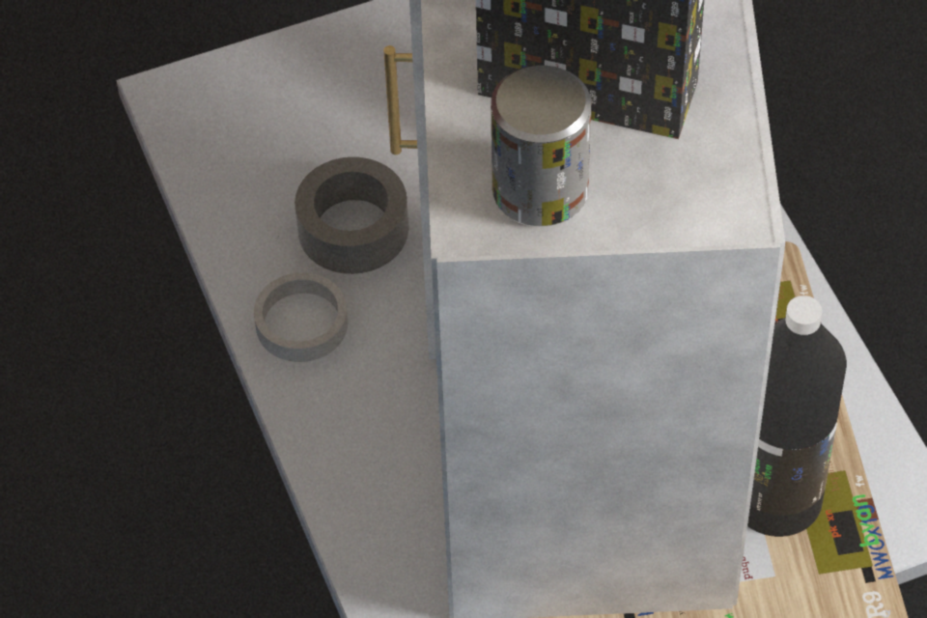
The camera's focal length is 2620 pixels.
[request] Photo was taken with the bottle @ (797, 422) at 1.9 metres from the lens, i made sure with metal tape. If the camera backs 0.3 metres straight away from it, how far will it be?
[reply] 2.2 metres
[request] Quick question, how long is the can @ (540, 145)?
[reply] 0.1 metres
